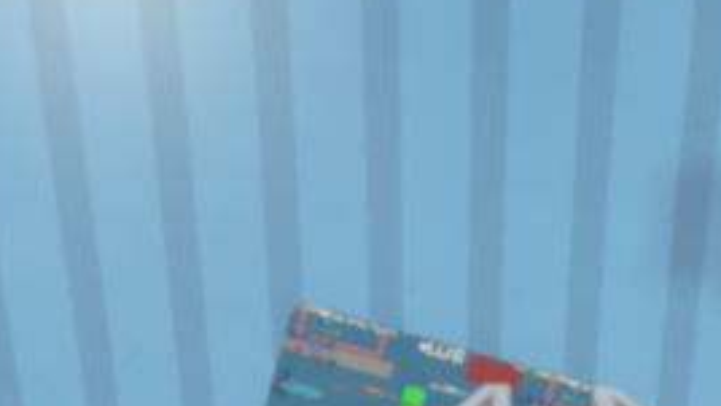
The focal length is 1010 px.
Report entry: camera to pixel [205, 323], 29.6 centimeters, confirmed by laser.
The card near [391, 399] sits 29.6 centimeters from the camera.
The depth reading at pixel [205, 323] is 29.6 centimeters.
